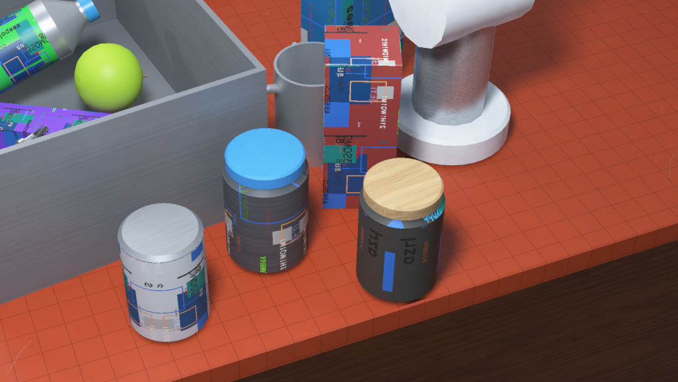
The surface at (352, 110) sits 1.082 m from the camera.
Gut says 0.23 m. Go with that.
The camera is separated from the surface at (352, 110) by 1.082 m.
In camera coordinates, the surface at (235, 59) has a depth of 1.1 m.
